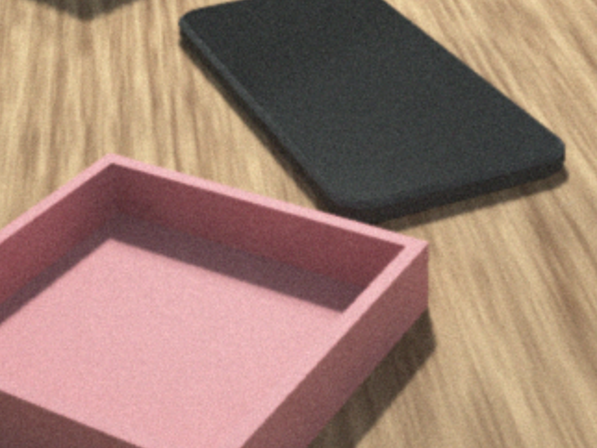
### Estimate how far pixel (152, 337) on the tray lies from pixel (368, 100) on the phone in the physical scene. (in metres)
0.131 m

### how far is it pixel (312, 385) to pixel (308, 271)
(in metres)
0.065 m

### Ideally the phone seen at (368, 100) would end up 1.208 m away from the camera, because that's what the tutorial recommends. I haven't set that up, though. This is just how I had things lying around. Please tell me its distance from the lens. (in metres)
0.43 m

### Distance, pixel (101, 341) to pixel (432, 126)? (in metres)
0.135 m

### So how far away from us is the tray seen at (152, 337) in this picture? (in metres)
0.336 m

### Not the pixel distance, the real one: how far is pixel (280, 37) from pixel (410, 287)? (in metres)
0.168 m

